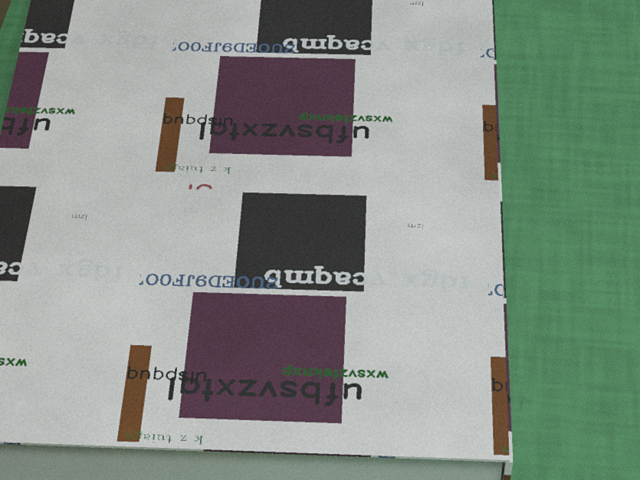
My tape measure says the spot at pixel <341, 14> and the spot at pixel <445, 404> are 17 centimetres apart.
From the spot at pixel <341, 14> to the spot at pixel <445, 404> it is 17 centimetres.
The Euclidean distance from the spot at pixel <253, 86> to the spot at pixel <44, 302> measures 11.2 centimetres.
